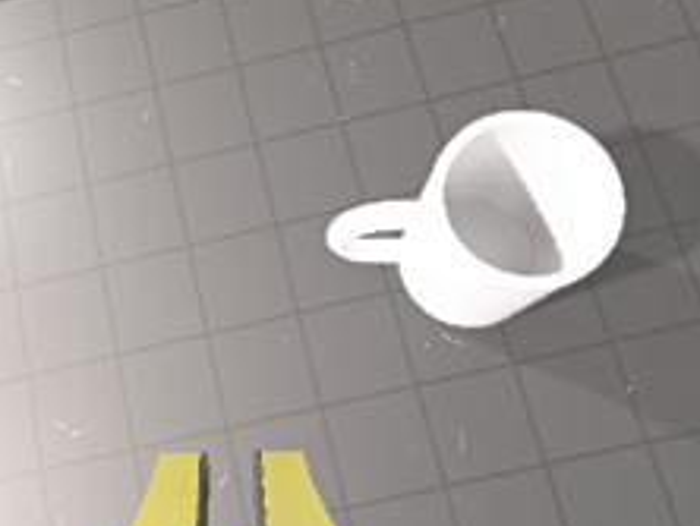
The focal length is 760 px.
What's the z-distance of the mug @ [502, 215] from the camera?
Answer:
approximately 396 millimetres
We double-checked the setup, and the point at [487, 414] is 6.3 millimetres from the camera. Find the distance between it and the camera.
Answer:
That 6.3 millimetres doesn't fit this picture. I'd estimate 380 millimetres.
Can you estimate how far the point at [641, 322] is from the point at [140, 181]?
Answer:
approximately 257 millimetres
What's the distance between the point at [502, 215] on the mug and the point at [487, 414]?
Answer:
approximately 96 millimetres
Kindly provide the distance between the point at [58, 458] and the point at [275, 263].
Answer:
approximately 144 millimetres
